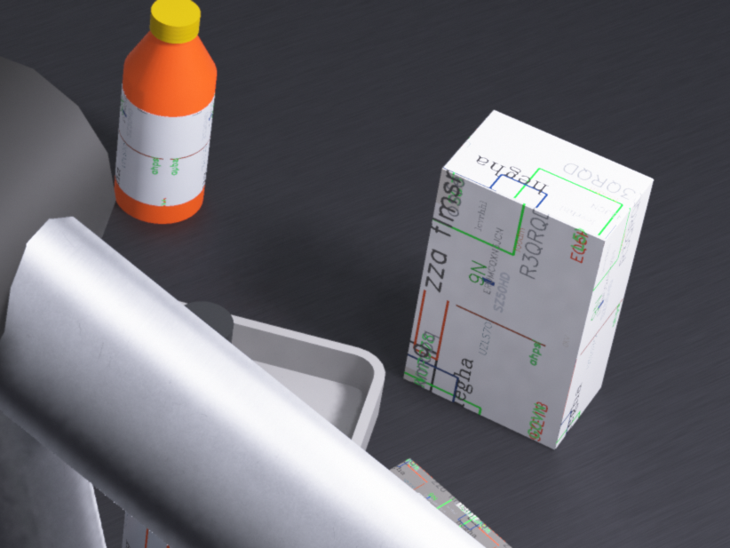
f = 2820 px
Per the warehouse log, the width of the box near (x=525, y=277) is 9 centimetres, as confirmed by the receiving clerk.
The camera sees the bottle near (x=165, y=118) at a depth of 131 centimetres.
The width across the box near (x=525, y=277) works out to 9 centimetres.
